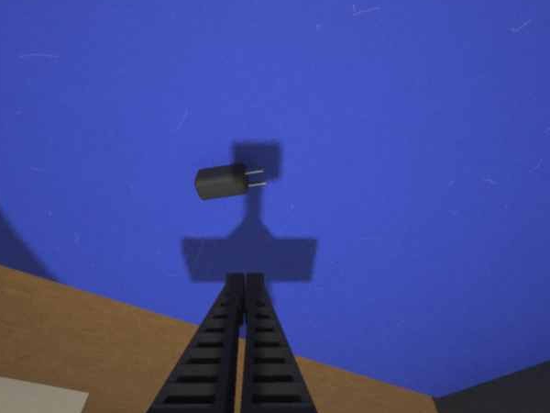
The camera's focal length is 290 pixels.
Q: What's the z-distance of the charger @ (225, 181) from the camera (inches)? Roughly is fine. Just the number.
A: 9
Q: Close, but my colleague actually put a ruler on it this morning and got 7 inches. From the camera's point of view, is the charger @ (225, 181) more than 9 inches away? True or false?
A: False.
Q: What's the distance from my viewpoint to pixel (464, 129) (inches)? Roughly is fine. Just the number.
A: 7
